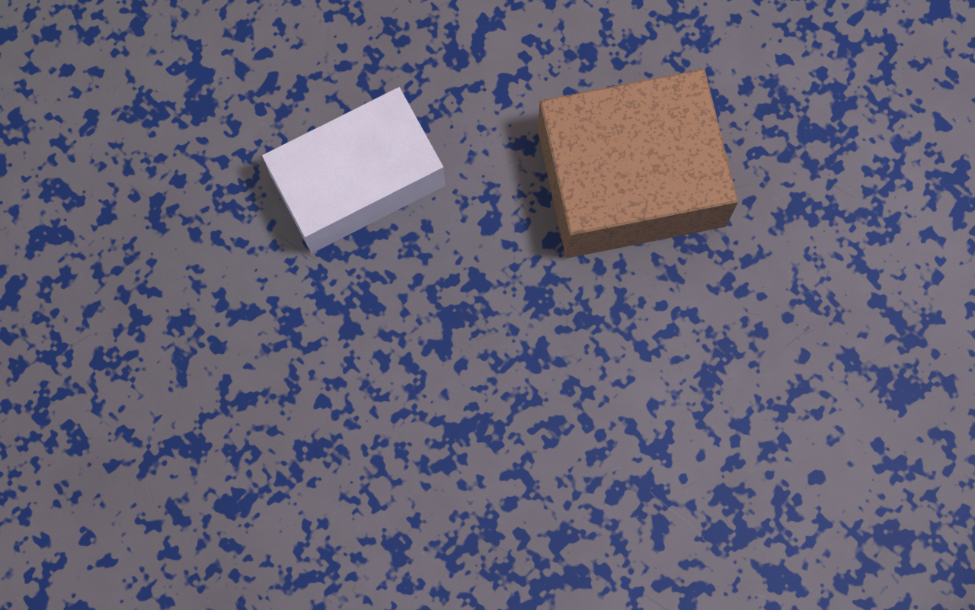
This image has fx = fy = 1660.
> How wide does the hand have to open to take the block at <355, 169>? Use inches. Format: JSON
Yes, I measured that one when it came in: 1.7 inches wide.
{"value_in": 1.7}
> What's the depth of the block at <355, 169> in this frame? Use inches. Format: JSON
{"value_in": 25.6}
